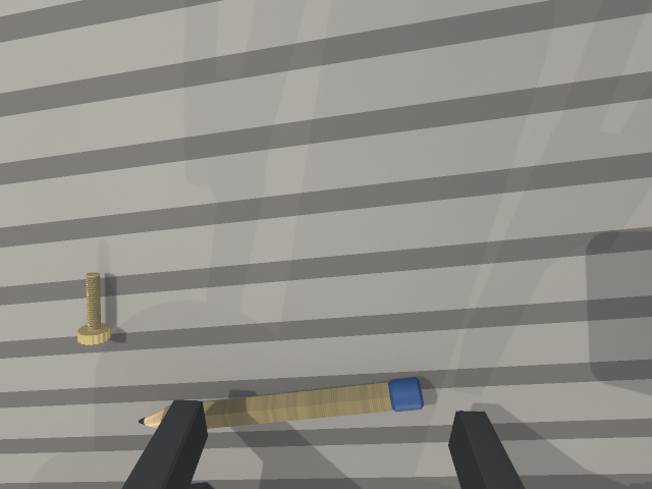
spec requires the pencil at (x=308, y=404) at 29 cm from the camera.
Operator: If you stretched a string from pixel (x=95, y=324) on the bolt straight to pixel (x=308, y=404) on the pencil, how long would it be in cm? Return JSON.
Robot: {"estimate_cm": 7.5}
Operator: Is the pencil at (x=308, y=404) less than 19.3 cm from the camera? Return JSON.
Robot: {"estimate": true}
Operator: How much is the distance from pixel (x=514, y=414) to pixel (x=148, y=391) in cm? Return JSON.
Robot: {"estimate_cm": 12.7}
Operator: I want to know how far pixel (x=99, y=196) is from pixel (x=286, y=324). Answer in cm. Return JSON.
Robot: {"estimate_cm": 7.3}
